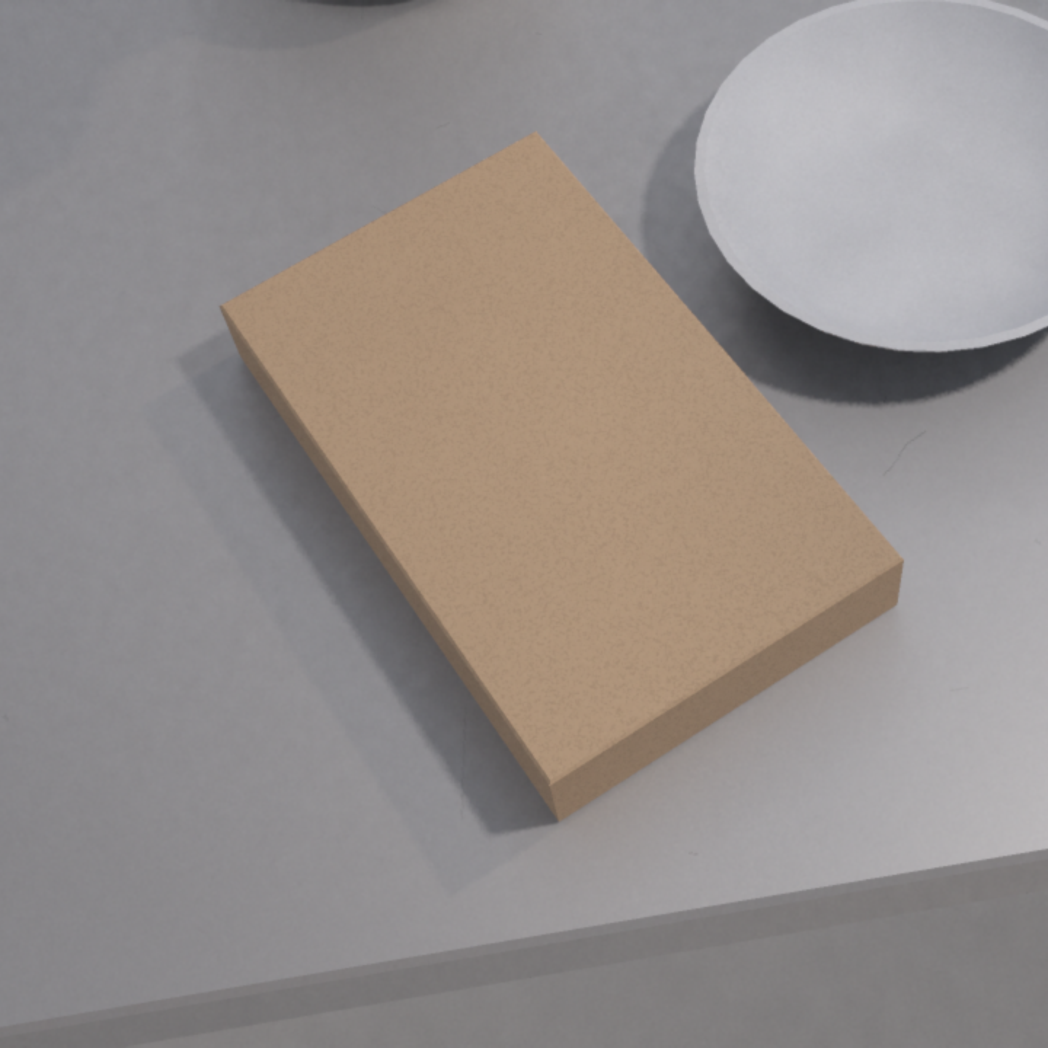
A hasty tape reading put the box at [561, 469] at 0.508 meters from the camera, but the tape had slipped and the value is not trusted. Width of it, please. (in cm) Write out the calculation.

Distance: about 50.3 cm
Opposite edges: (389, 571), (719, 345)
Size in pixels = sqrt((719 - 389)^2 + (571 - 345)^2) = 400 px
Focal length: about 1880 px
True size = distance * size in pixels / focal length = 50.3 * 400 / 1880 = 10.7 cm
